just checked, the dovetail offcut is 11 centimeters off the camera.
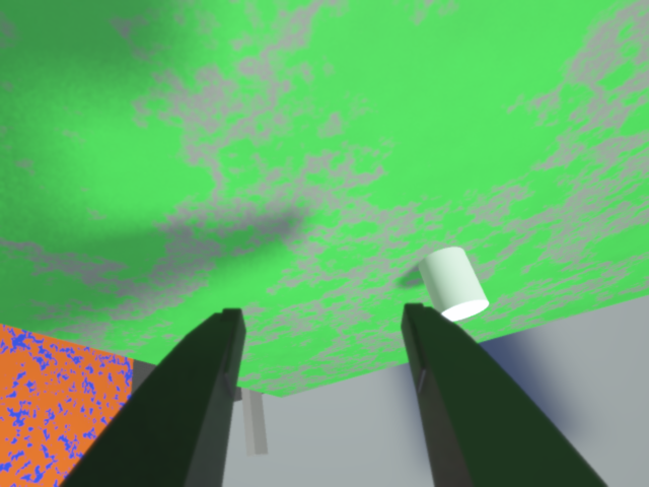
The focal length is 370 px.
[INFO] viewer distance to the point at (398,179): 16.4 centimeters
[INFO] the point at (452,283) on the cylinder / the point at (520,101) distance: 11.1 centimeters
